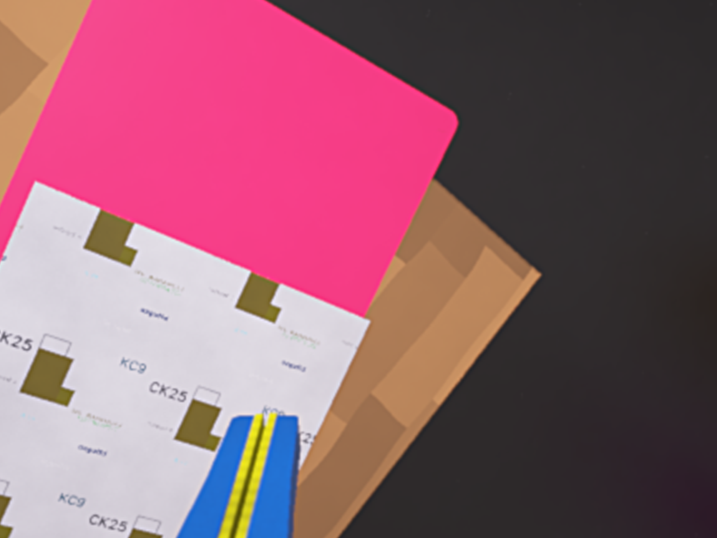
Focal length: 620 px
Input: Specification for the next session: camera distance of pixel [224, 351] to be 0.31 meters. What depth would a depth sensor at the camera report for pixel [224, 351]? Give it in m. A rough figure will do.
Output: Around 0.39 meters
